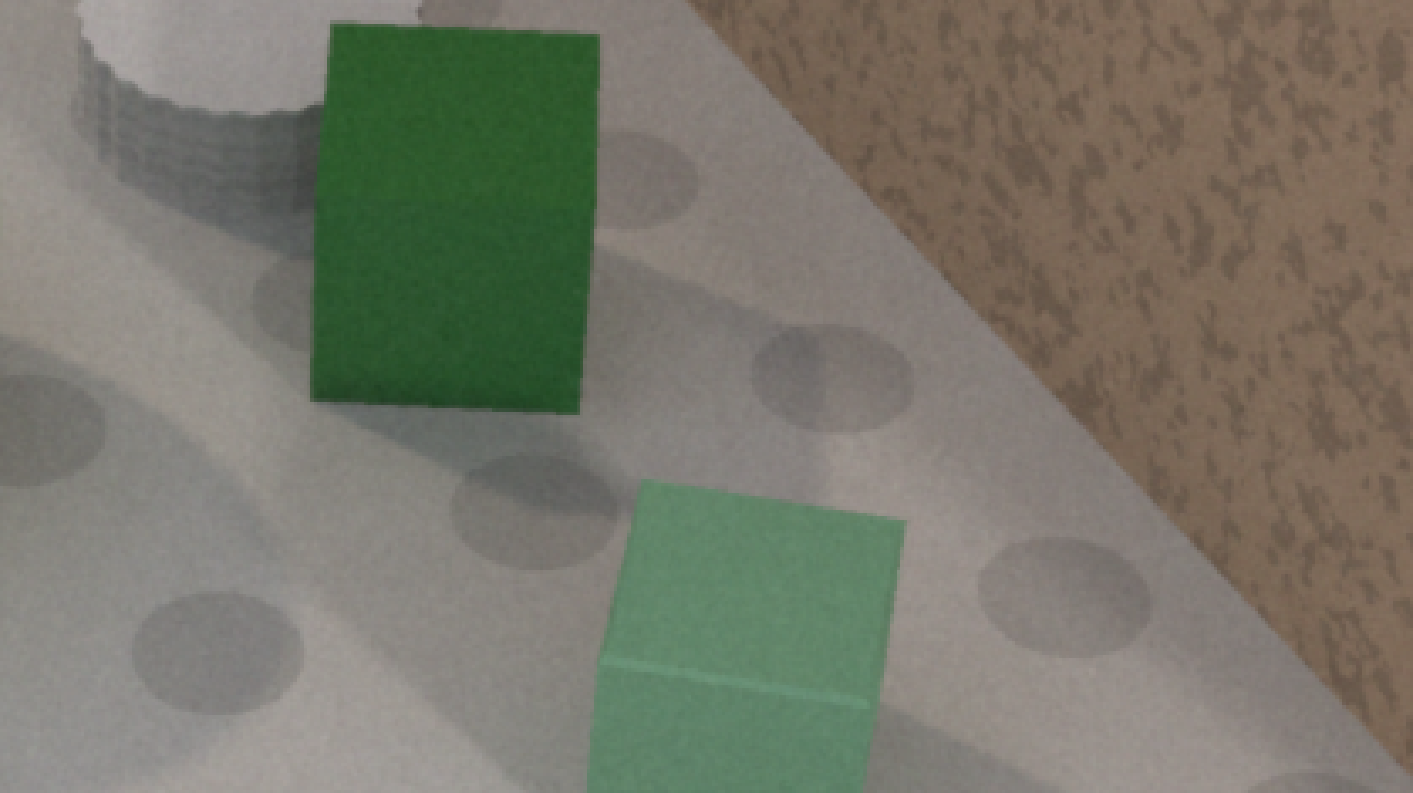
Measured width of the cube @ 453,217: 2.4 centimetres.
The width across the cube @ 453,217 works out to 2.4 centimetres.
